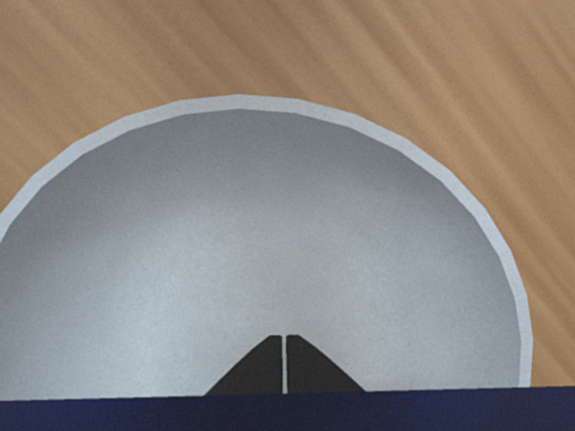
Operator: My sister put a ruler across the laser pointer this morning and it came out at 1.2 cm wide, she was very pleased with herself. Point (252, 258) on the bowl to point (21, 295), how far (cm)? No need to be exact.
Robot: approx. 6 cm
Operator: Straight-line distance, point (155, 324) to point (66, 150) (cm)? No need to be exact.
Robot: approx. 7 cm
